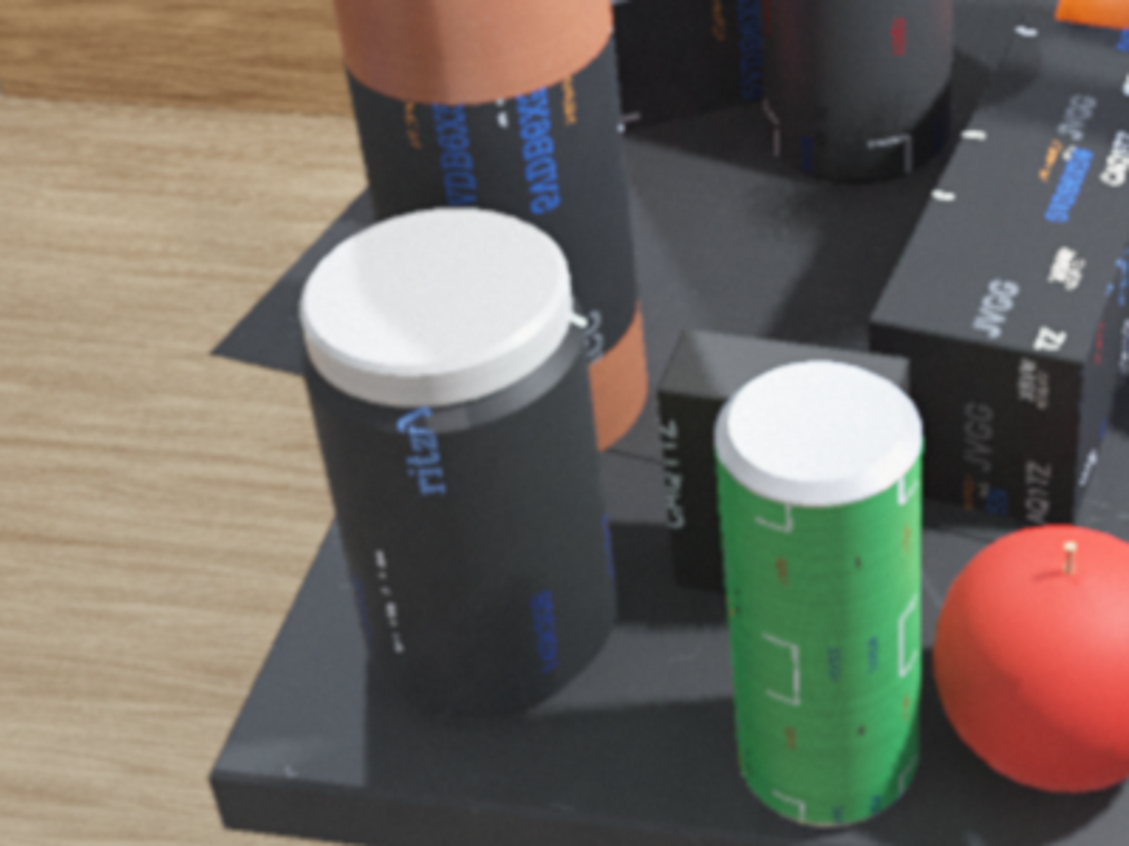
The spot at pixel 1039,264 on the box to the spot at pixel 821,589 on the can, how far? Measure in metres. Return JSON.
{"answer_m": 0.185}
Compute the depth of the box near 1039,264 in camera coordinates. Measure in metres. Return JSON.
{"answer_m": 0.641}
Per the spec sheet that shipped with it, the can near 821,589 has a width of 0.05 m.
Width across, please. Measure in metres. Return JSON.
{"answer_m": 0.05}
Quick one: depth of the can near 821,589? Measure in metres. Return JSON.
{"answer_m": 0.49}
